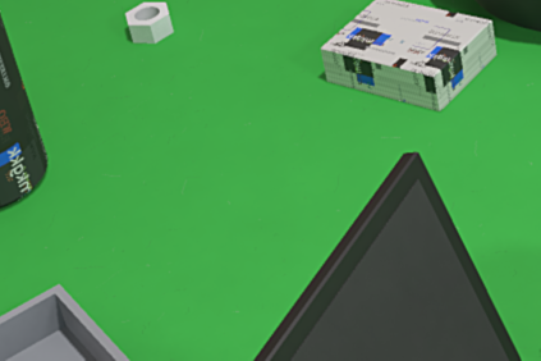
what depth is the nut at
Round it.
116 centimetres.
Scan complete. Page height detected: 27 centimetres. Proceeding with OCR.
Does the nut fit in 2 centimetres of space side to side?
No.
